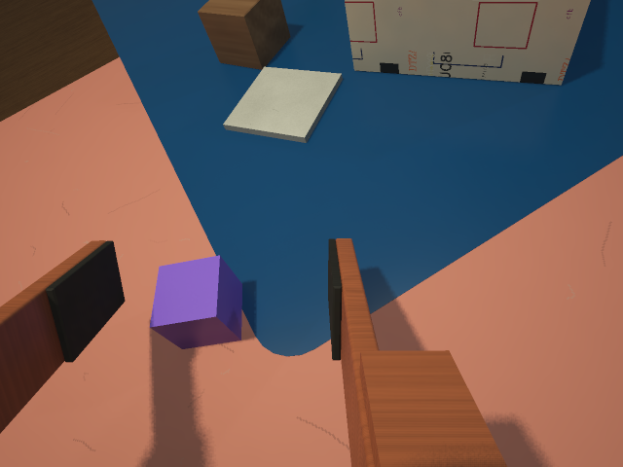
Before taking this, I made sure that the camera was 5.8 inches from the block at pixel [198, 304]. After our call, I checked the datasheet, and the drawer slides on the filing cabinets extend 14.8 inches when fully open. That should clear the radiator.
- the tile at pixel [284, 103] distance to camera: 9.2 inches
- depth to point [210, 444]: 5.7 inches
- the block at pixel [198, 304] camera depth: 5.8 inches
